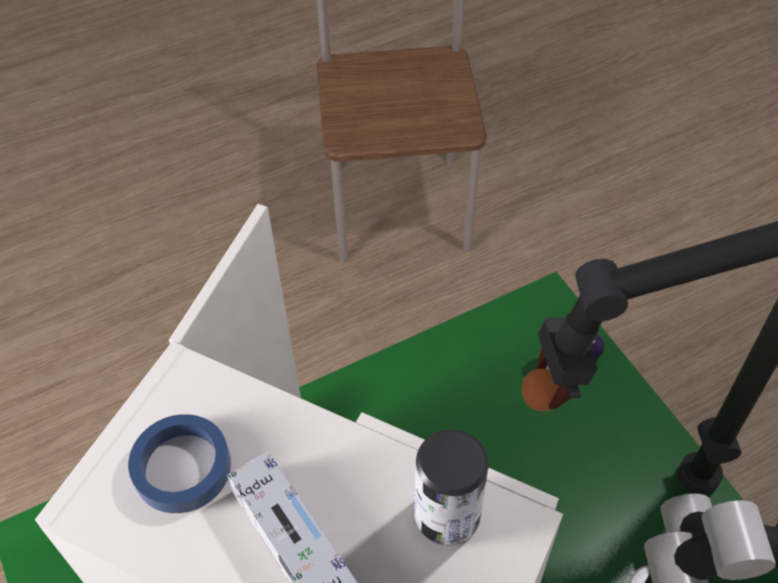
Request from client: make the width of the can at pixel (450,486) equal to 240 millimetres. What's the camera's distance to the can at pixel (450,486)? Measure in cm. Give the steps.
Actual span ≈ 6.3 cm
Edge pixels: (415, 486), (484, 488)
Span in pixels = √((484 - 415)² + (488 - 486)²) = 69 px
Focal length ≈ 930 px
Depth = focal length × actual span / span in pixels = 930 × 6.3 / 69 = 84.9 cm
